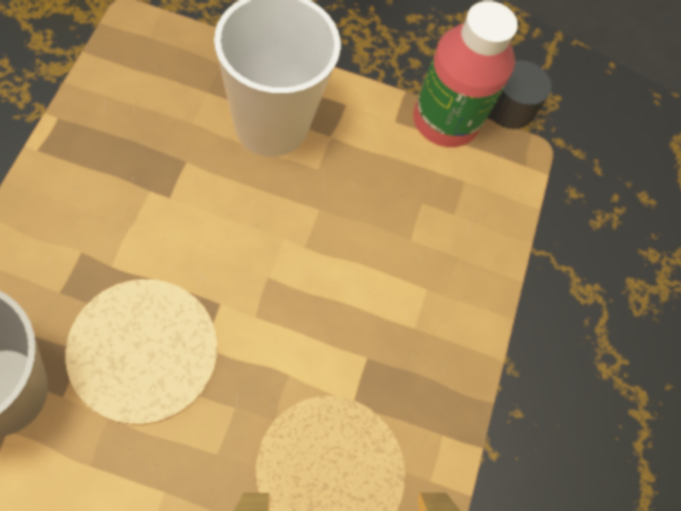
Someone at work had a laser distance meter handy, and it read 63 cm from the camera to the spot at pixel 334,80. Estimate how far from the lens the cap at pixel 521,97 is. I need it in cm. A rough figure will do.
60
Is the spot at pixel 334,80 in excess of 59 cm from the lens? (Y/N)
Y
